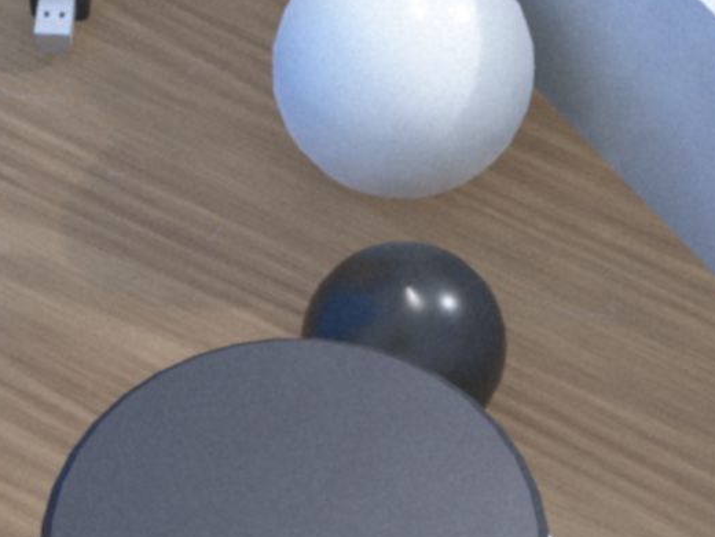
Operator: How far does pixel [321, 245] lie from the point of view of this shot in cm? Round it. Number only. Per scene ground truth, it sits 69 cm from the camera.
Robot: 69
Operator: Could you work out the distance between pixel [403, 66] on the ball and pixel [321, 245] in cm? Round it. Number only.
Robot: 5
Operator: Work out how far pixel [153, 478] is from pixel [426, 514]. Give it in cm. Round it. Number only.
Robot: 4
